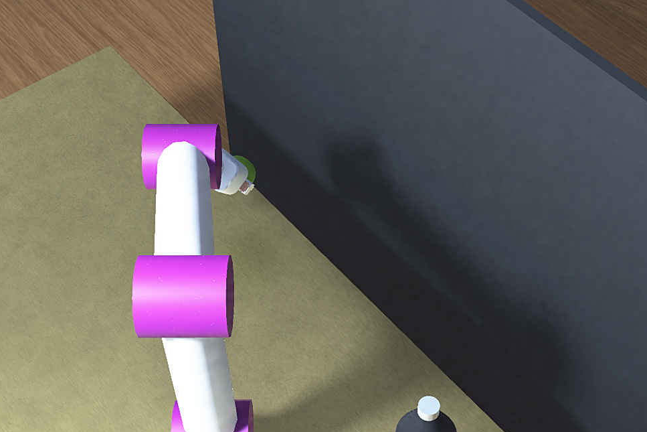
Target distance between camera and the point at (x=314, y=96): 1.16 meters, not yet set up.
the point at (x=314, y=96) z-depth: 2.53 meters
